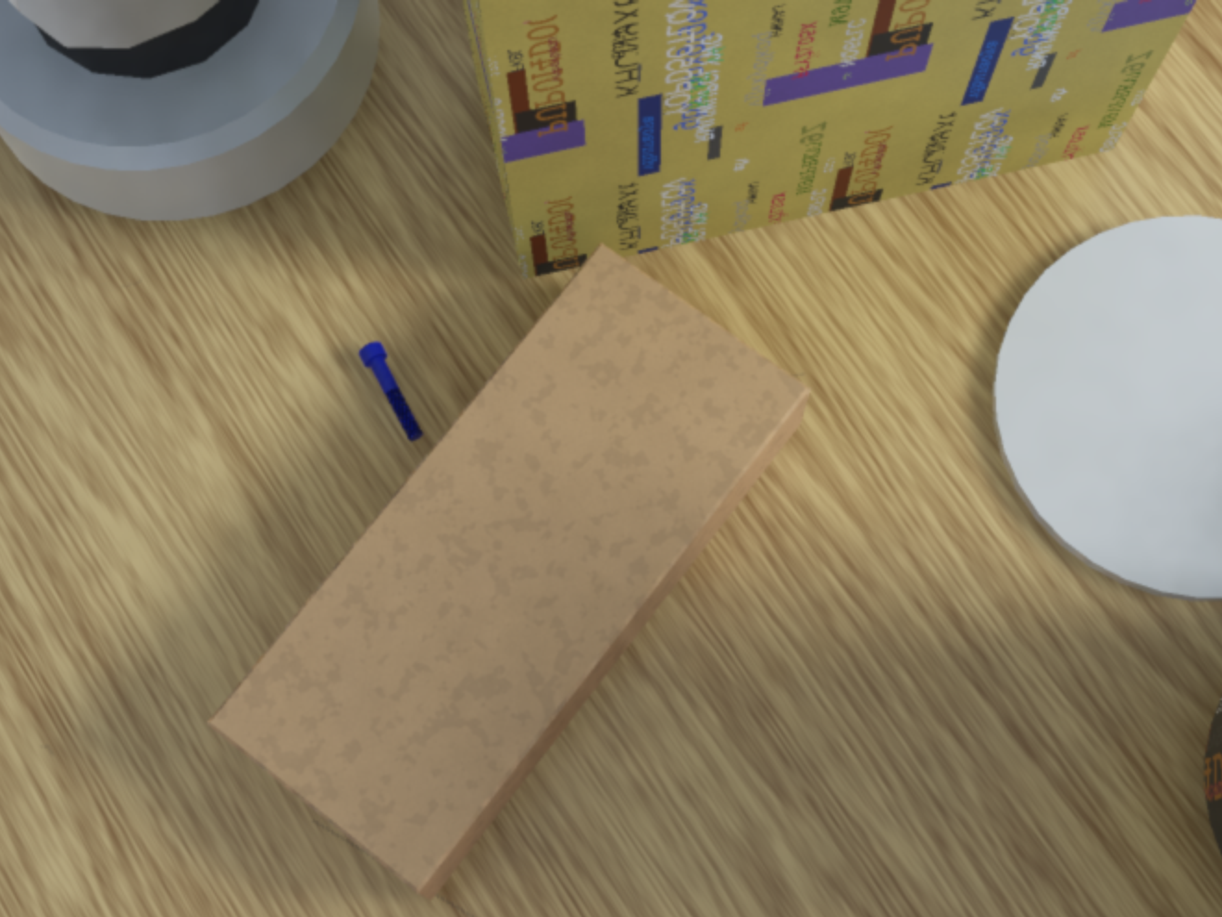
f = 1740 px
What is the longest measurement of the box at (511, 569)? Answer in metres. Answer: 0.14 m
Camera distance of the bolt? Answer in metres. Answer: 0.418 m
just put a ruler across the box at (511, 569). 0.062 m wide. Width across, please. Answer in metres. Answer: 0.062 m
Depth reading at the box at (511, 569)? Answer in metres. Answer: 0.383 m
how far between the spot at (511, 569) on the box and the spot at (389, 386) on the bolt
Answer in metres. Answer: 0.063 m
